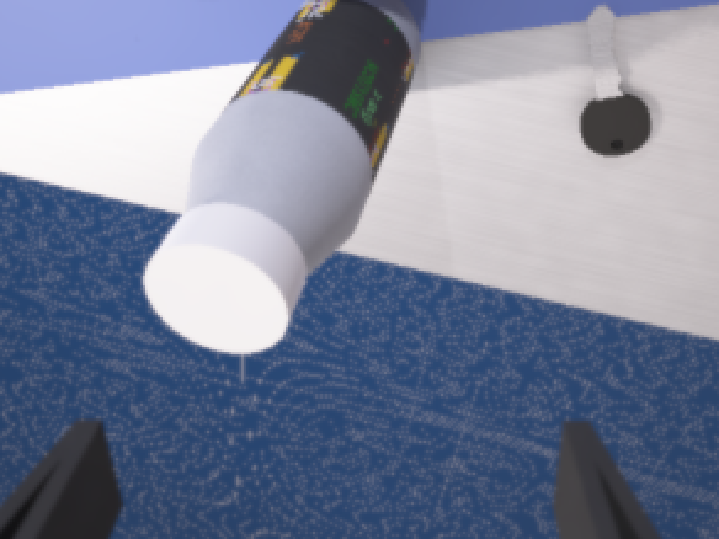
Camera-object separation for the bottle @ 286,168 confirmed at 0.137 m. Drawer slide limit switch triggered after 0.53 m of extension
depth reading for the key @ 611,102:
0.199 m
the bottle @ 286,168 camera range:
0.137 m
